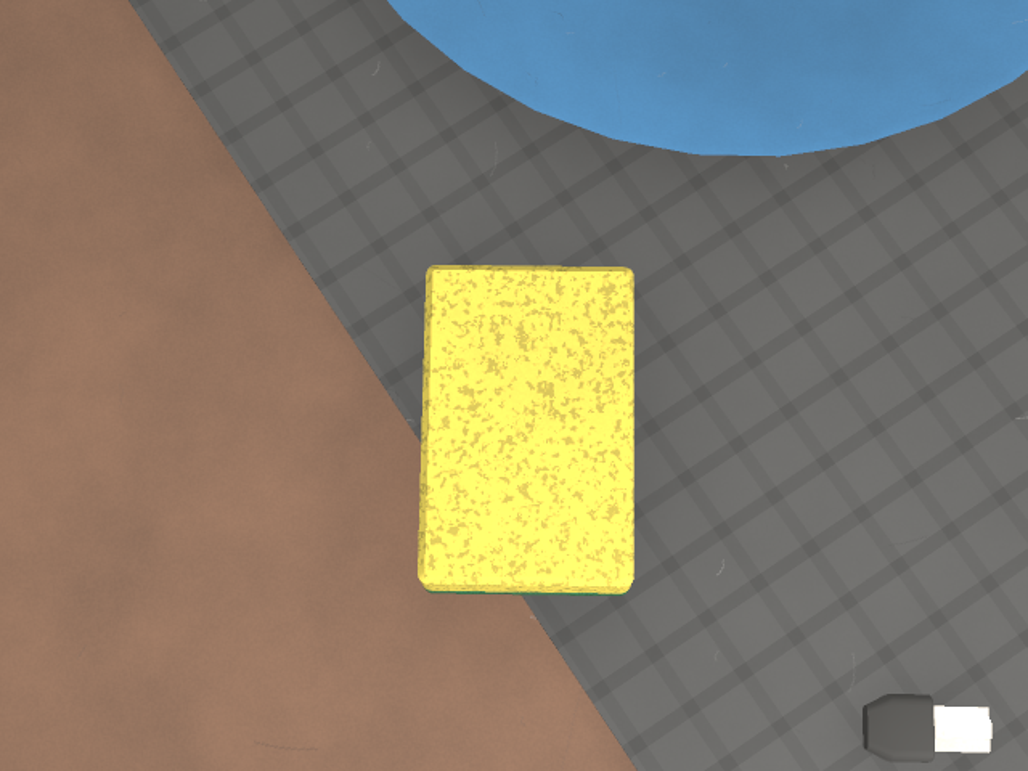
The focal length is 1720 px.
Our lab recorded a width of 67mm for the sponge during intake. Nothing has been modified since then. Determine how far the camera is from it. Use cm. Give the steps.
Physical span: about 6.7 cm (given)
Edges: (423, 430), (633, 430)
Span in pixels = 633 - 423 = 210 px
Depth = focal length * physical span / span in pixels = 1720 * 6.7 / 210 = 54.9 cm
